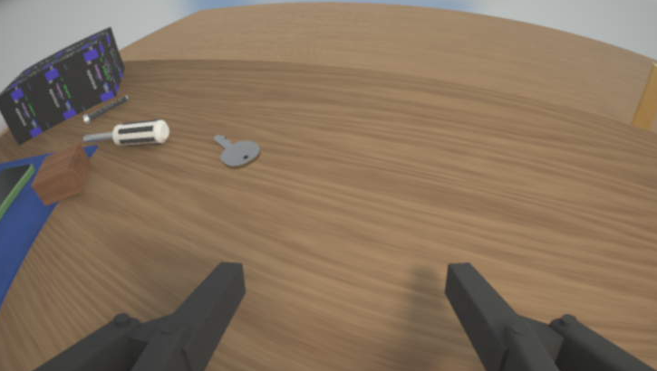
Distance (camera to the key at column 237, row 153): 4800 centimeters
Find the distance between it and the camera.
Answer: About 21.1 centimeters, going by the photo. Is 4800 centimeters a typo?
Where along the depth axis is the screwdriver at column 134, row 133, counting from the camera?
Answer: 22.4 centimeters
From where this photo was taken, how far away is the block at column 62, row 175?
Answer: 18.8 centimeters
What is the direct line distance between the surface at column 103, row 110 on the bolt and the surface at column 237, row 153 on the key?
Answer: 21 centimeters
